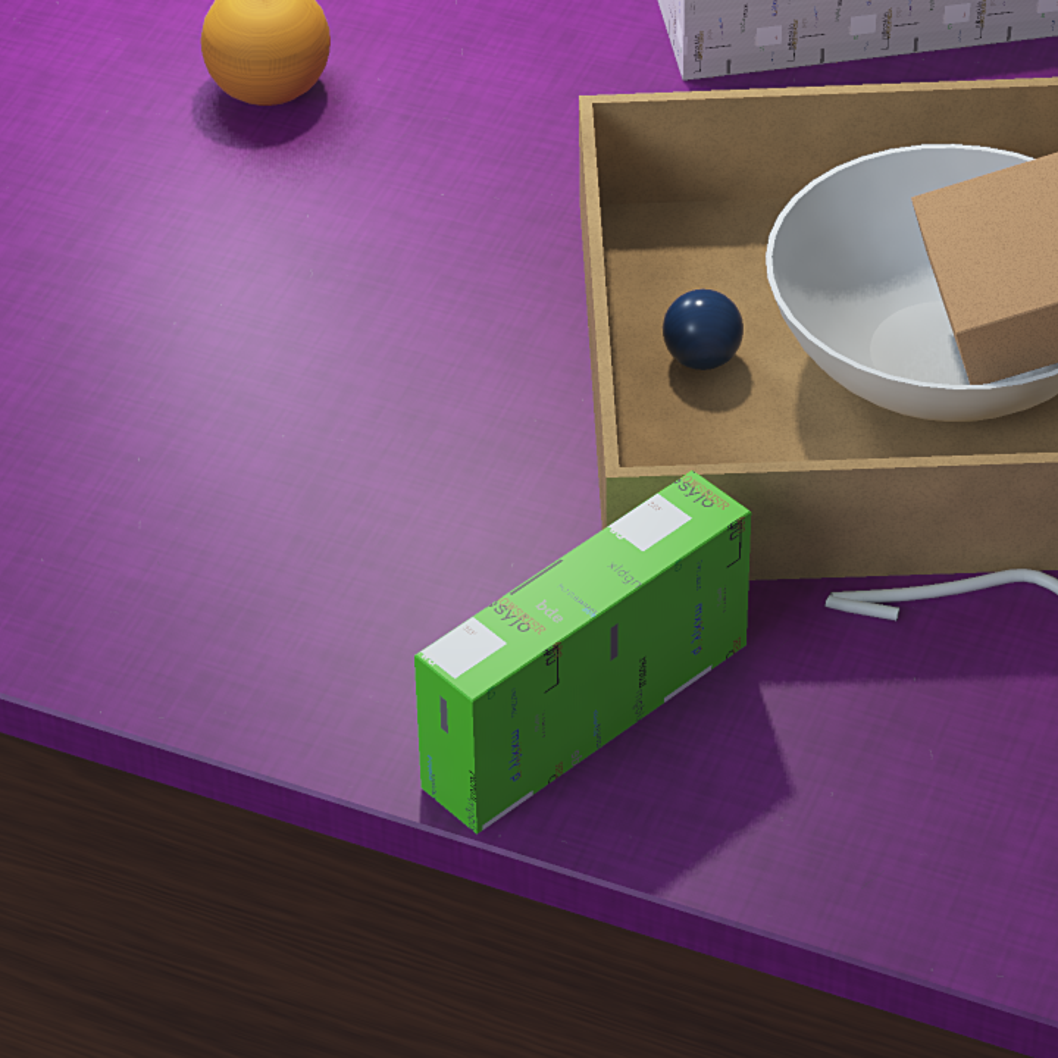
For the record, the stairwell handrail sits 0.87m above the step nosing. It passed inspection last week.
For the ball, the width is 0.04m.
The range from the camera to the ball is 1.95m.
